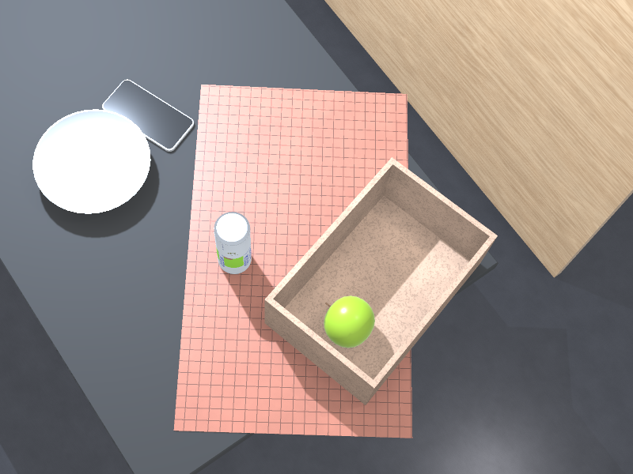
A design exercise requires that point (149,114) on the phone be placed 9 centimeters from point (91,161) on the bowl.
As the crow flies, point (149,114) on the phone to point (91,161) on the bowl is 13 centimeters.
